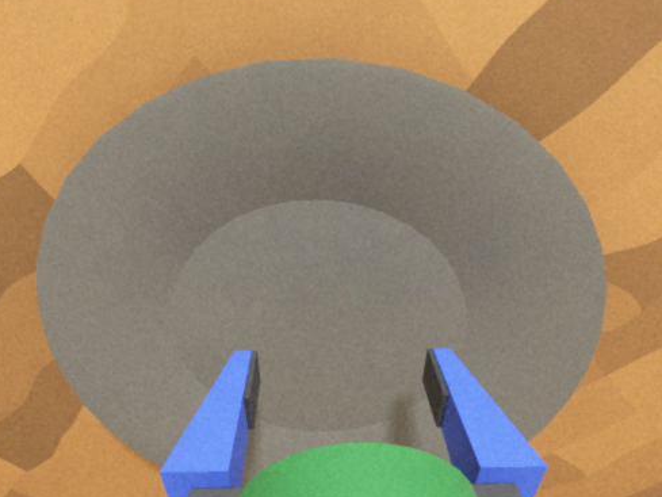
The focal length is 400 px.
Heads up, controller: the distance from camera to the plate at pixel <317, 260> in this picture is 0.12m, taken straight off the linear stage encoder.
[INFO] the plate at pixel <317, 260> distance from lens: 0.12m
